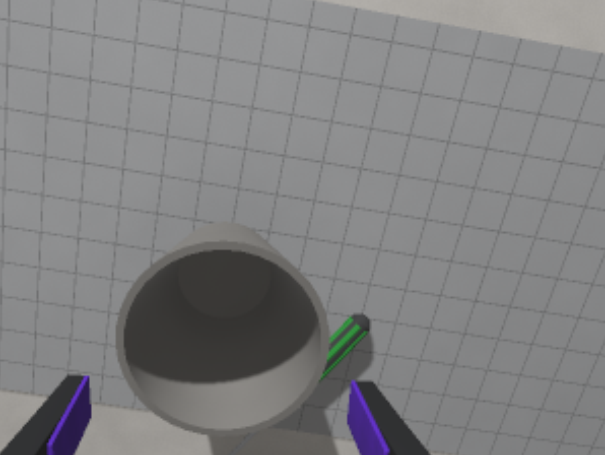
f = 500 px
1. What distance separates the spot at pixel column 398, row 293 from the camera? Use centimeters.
27.3 cm
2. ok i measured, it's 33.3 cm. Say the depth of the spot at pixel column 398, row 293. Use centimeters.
33.3 cm
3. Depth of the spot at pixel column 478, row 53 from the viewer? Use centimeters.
30.7 cm
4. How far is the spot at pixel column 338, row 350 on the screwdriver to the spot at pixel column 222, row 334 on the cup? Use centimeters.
7.5 cm
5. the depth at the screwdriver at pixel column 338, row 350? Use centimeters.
31.9 cm
